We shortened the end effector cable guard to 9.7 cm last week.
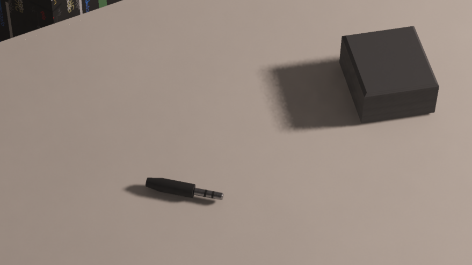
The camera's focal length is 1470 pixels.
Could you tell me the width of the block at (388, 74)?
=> Around 4 cm.
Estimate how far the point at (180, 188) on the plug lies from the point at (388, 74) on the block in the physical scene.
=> Around 12 cm.
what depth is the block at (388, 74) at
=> Around 70 cm.
